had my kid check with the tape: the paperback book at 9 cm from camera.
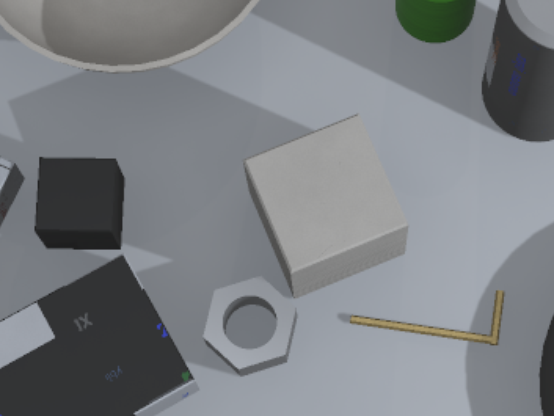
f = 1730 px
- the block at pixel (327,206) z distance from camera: 76 cm
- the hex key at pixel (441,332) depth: 80 cm
